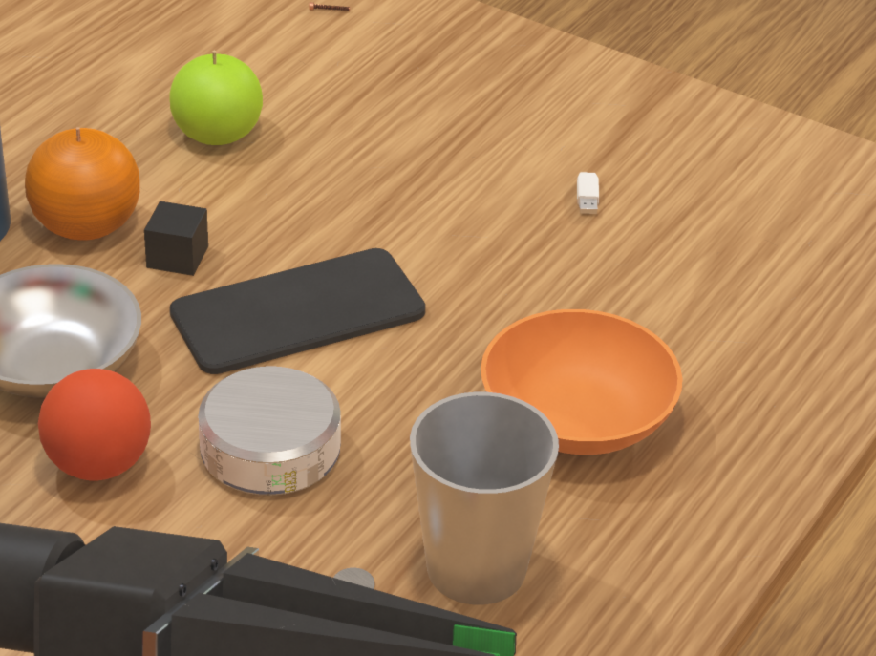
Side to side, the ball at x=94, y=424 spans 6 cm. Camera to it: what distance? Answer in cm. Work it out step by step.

Actual size = 6.0 cm (as stated)
Opposite edges: (38, 424), (150, 424)
Apparent size = 150 − 38 = 112 px
Focal length ≈ 2200 px
Depth = focal length × actual size / apparent size = 2200 × 6.0 / 112 = 117.9 cm
